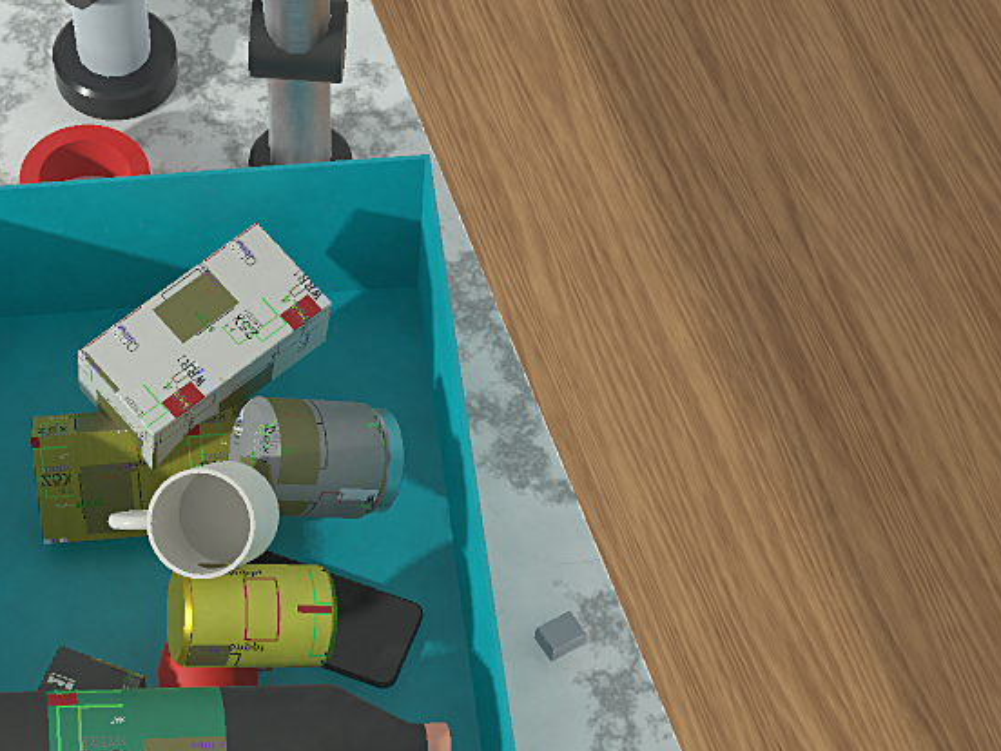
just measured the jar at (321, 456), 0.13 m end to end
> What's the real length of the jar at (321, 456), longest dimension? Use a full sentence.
Along its longest axis, the jar at (321, 456) measures 0.13 m.
